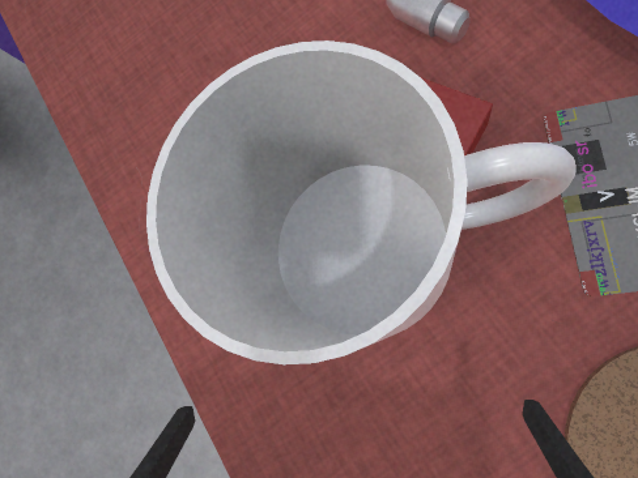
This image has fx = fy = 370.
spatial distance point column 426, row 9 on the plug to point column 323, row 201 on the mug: 10.4 cm
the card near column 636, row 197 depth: 14.1 cm
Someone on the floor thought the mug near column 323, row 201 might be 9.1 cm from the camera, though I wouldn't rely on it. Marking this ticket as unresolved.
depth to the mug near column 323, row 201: 18.3 cm
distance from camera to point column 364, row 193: 17.7 cm
